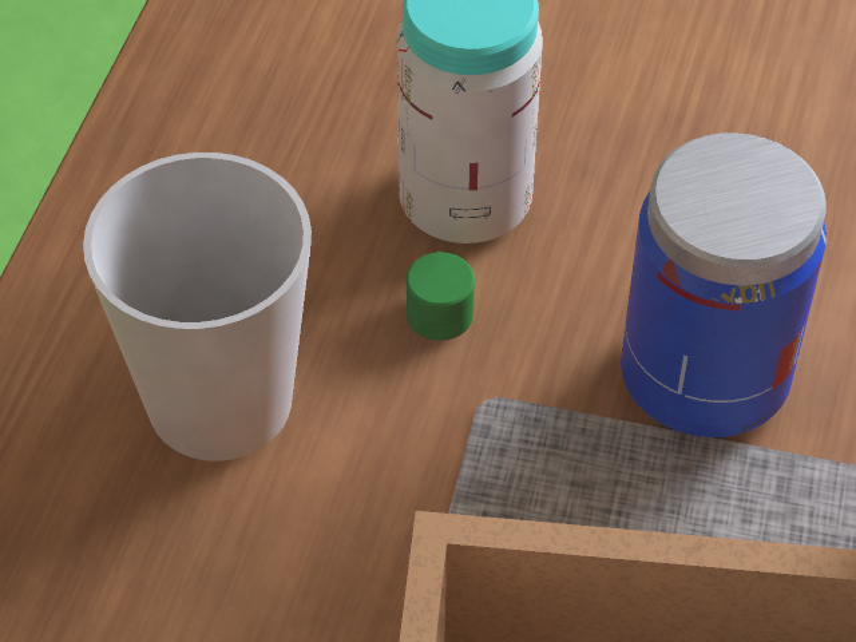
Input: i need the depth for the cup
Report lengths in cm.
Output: 86
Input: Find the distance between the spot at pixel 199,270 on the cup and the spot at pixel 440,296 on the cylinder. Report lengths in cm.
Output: 10.2
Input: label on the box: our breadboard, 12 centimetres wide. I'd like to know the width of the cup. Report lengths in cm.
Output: 8.2
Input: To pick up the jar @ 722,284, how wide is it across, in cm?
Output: 7
